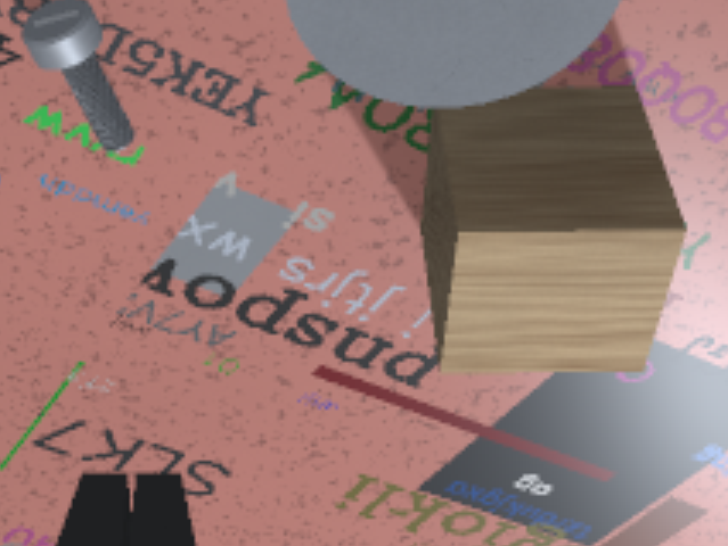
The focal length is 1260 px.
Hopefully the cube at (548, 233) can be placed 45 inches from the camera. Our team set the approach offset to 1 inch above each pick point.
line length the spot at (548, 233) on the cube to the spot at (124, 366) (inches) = 4
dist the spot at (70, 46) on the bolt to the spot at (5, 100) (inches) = 1
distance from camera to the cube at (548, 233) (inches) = 7
